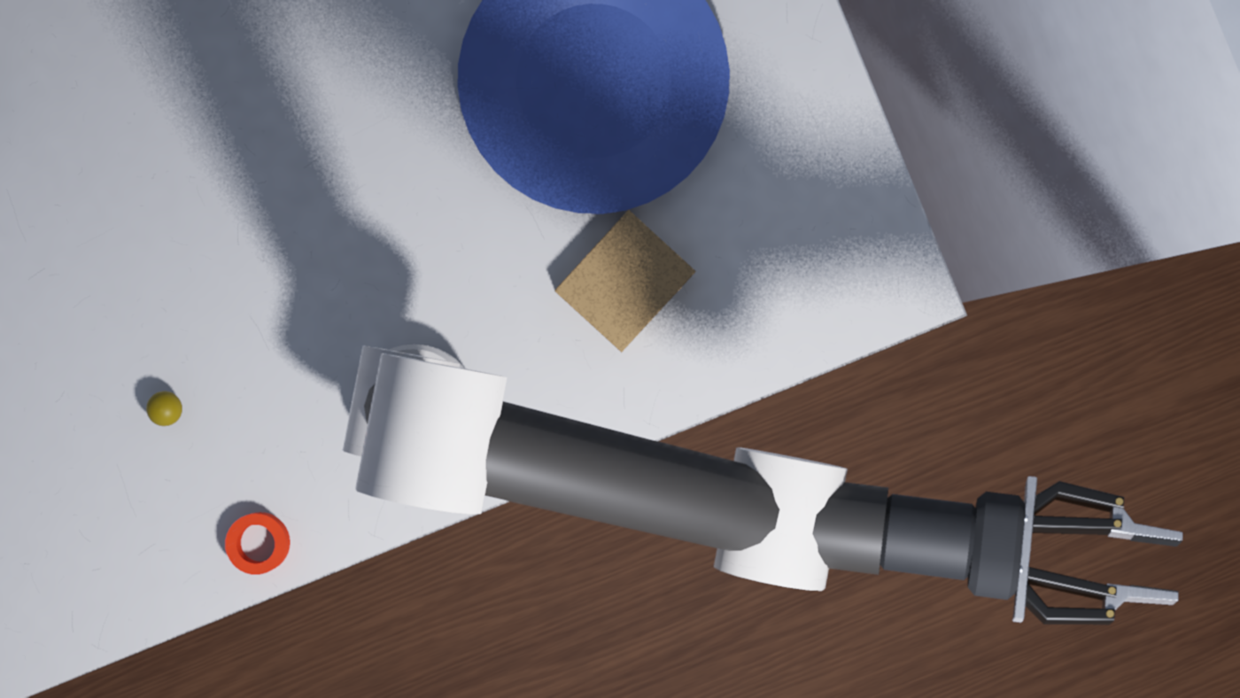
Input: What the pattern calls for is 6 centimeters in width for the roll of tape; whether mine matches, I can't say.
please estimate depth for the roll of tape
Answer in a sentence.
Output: Measured from the camera, the roll of tape is 147 centimeters away.
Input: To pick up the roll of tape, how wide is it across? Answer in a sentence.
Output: The span of the roll of tape from edge to edge is 5 centimeters.
